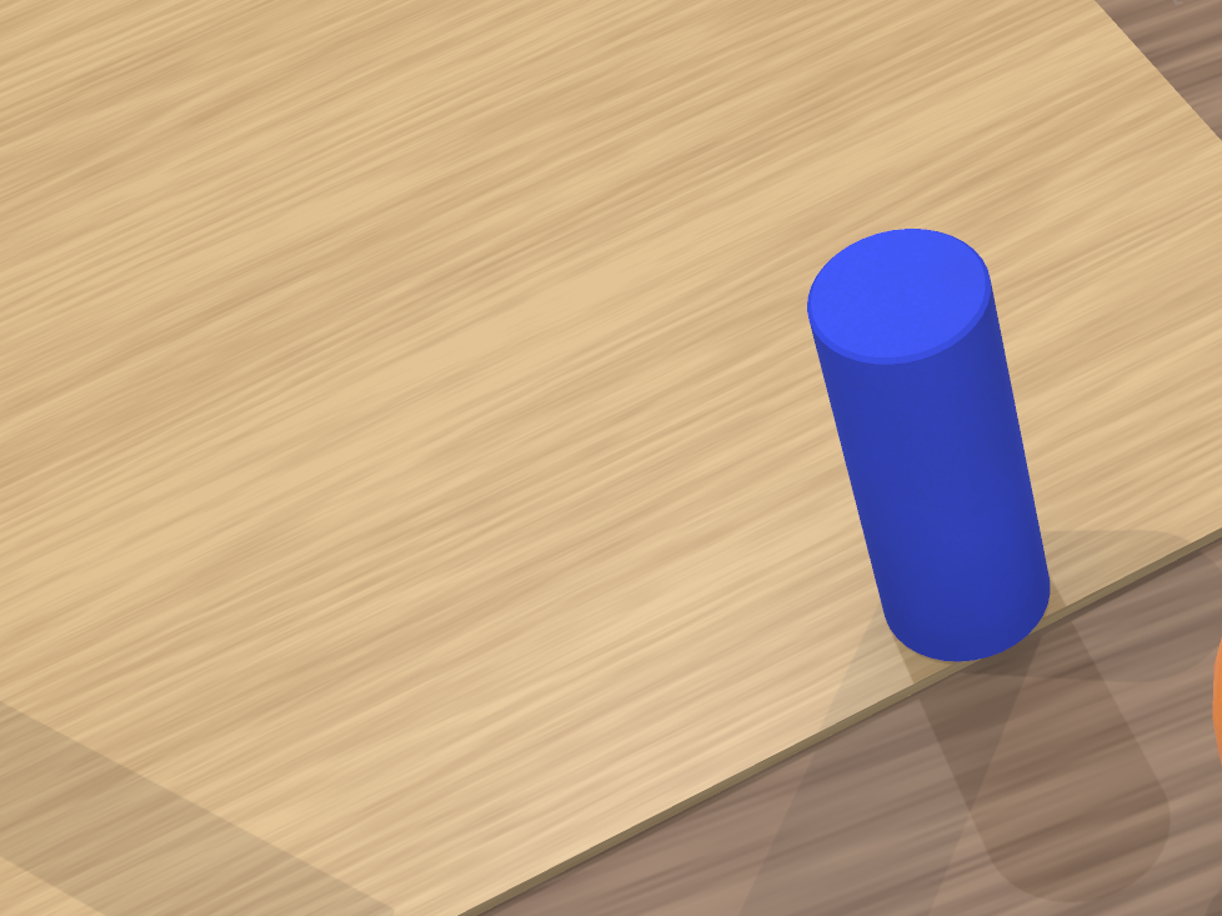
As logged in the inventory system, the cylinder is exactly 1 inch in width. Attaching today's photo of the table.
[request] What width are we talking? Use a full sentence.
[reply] The physical width of the cylinder comes out to 1 inch.
